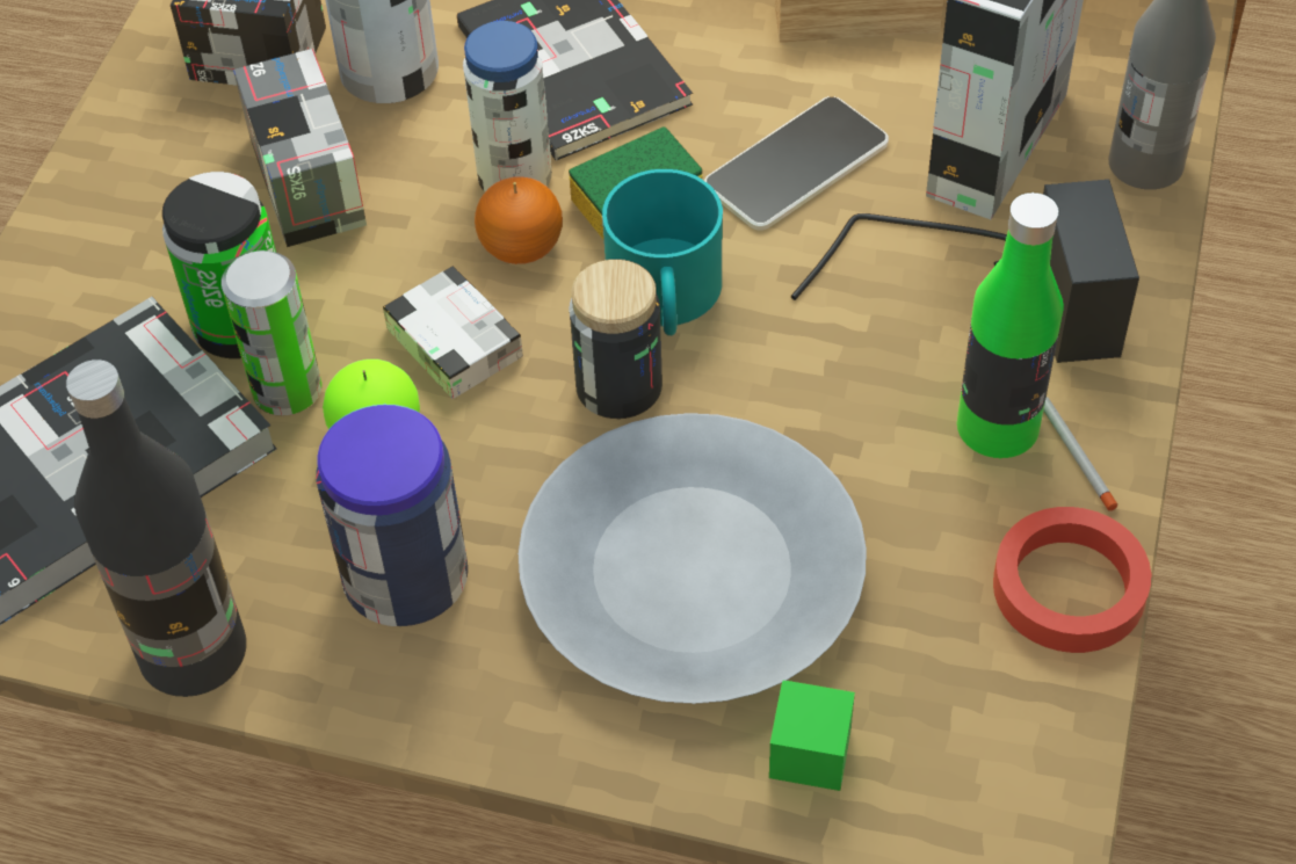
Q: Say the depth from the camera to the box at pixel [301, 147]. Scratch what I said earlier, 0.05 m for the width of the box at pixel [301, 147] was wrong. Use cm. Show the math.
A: Real size ≈ 7.0 cm
Edge pixels: (257, 161), (343, 132)
Apparent size = √((343 - 257)² + (161 - 132)²) = 91 px
Focal length ≈ 2150 px
Depth = focal length · real size / apparent size = 2150 · 7.0 / 91 = 165.4 cm
